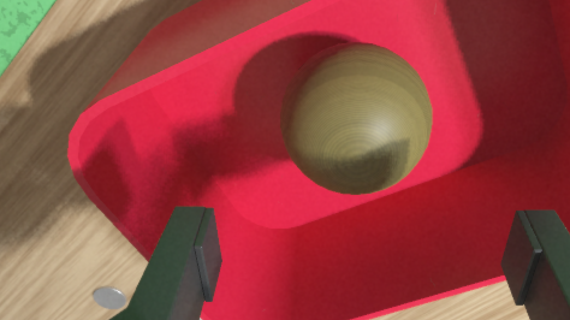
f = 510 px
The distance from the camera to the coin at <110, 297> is 14 in.
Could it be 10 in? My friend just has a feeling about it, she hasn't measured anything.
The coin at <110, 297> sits 14 in from the camera.
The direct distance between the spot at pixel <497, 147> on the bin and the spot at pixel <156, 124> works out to 7 in.
